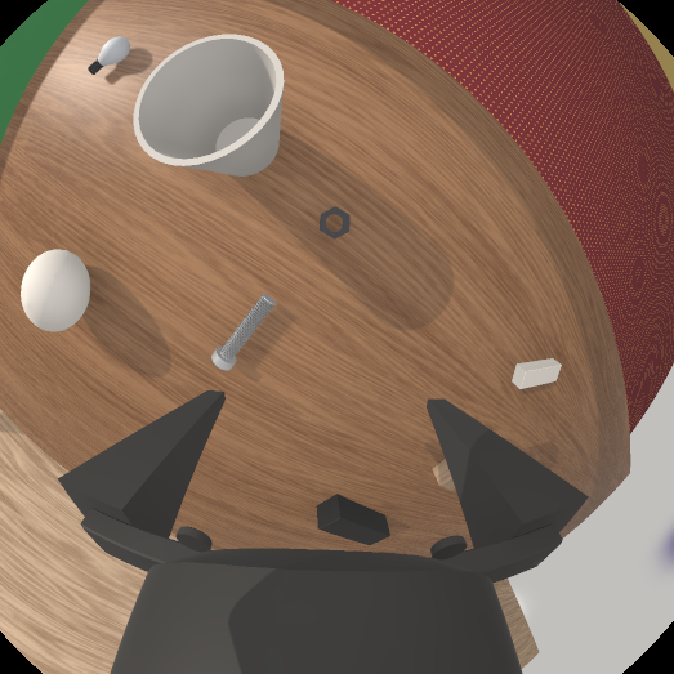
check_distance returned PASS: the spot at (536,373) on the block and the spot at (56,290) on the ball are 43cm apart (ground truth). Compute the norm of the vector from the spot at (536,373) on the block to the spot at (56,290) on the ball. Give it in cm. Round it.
43cm
